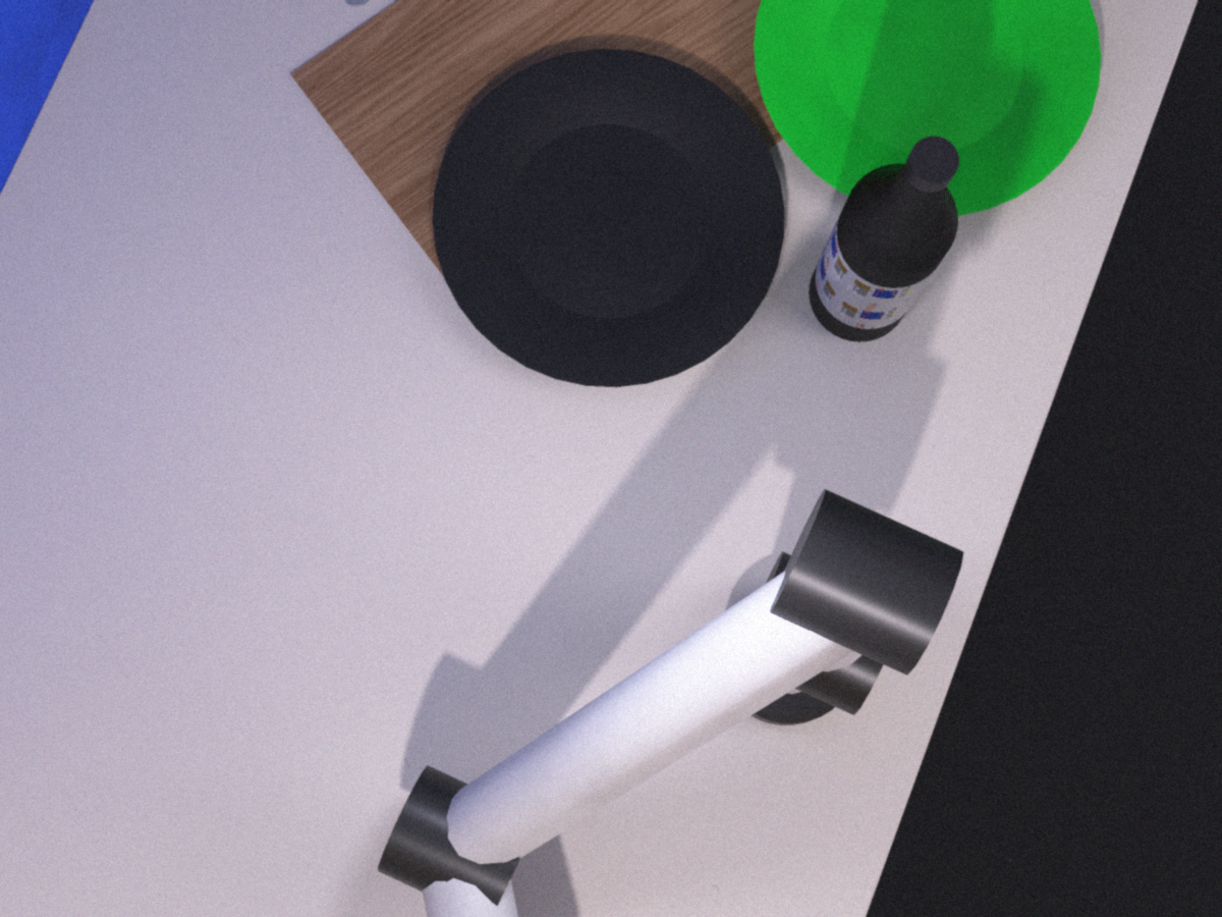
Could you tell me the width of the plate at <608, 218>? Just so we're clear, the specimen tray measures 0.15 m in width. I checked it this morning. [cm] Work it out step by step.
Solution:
Distance from the camera ≈ 143.4 cm
Edges: (433, 211), (783, 224)
Apparent size = √((783 - 433)² + (224 - 211)²) = 350 px
Focal length ≈ 1910 px
Physical size = distance from the camera × apparent size / focal length = 143.4 × 350 / 1910 = 26.3 cm
